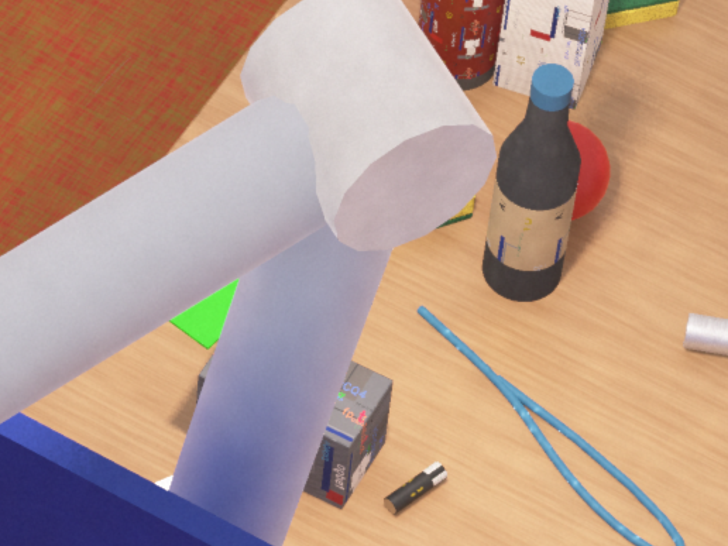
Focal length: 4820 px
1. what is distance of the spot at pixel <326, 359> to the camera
2.99 m or so.
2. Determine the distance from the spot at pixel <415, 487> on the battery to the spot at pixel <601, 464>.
0.14 m
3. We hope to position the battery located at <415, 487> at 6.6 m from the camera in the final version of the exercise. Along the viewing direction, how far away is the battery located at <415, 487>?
3.48 m.
